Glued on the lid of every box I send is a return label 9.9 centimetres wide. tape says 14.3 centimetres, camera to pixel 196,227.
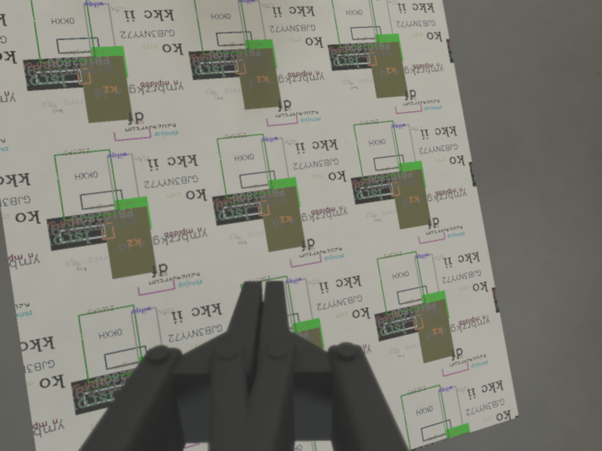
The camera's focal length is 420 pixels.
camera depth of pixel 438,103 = 16.9 centimetres
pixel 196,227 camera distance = 14.3 centimetres
